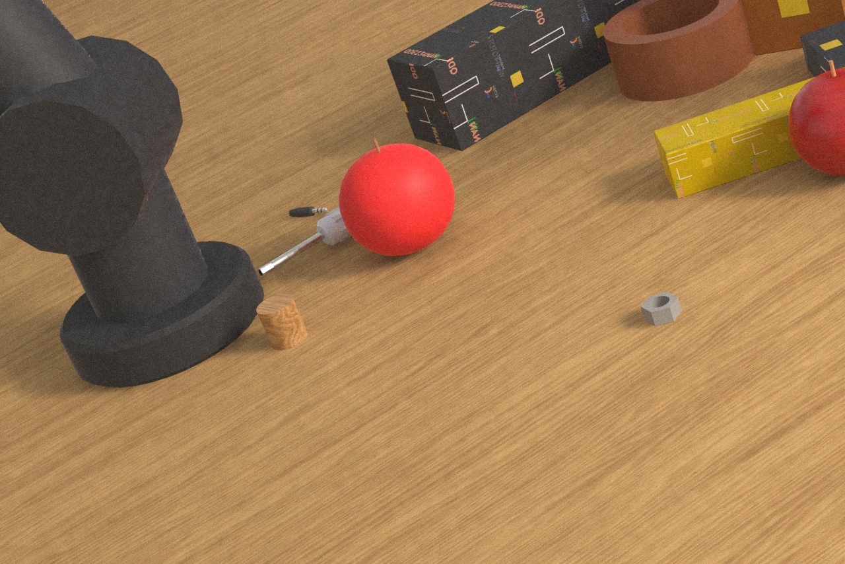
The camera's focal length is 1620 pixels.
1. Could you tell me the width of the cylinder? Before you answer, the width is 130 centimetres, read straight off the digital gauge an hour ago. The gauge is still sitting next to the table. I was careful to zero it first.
130 centimetres can't be right. It looks like about 2.5 centimetres.
